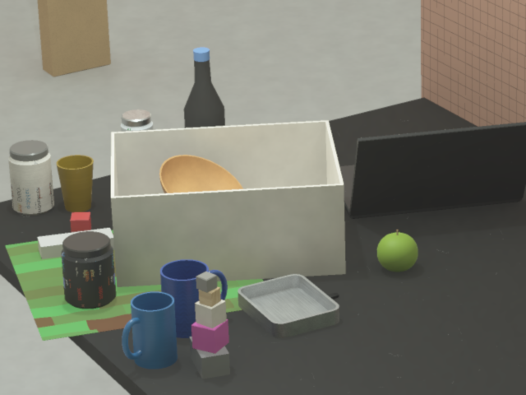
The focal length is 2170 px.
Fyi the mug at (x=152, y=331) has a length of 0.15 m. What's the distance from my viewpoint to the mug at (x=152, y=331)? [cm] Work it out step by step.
Physical size = 15.0 cm, as given
Endpoints: (146, 292), (150, 369)
Size in pixels = √((150 - 146)² + (369 - 292)²) = 77 px
Distance from the camera = focal length × physical size / size in pixels = 2170 × 15.0 / 77 = 422.7 cm
